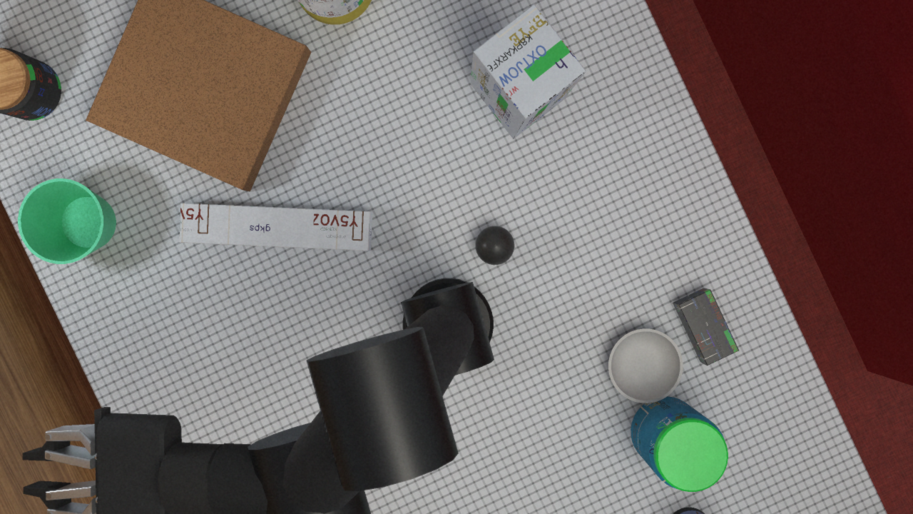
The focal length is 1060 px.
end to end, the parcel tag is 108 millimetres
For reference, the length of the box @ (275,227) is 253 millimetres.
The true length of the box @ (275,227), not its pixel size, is 253 millimetres.
